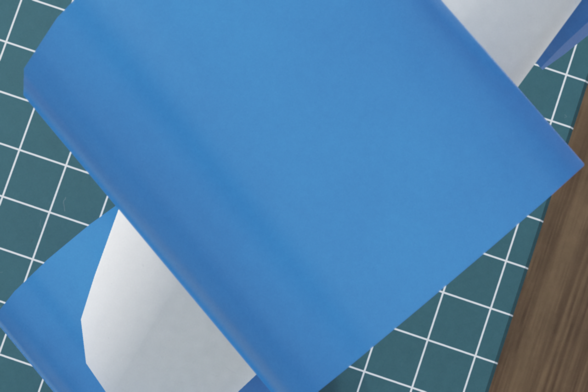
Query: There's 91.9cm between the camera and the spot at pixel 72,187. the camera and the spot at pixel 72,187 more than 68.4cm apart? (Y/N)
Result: Y
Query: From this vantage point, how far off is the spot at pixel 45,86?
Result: 40.4cm
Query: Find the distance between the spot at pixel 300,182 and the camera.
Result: 37.7cm
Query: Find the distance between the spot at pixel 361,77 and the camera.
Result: 37.9cm
